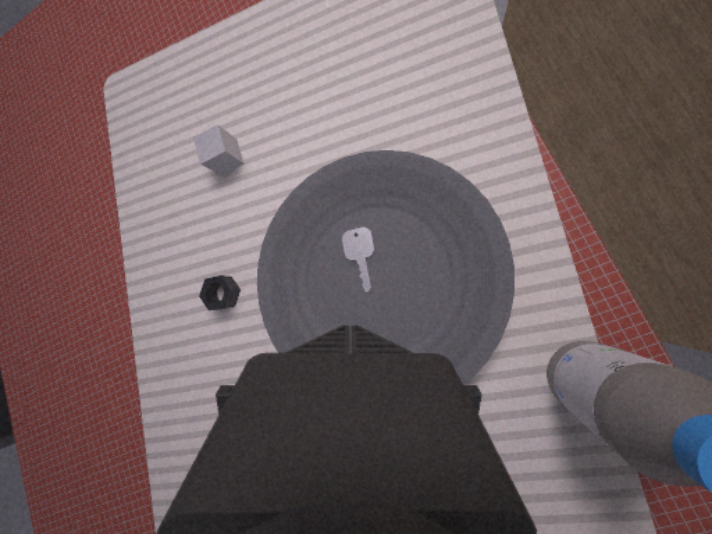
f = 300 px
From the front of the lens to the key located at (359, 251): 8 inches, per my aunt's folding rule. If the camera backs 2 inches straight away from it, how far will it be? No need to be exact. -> Going by the figure you gave, it's 10 inches.
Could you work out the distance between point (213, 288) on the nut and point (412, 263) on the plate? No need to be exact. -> Straight line: 6 inches.
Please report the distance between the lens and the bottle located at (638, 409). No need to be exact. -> 4 inches.
